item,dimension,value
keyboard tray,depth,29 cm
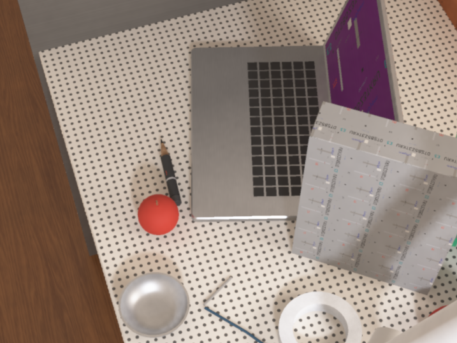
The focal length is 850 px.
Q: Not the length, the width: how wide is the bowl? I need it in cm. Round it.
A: about 10 cm
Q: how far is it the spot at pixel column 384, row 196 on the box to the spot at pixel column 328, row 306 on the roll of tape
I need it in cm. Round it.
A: about 21 cm
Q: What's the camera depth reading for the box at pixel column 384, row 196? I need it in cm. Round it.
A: about 104 cm
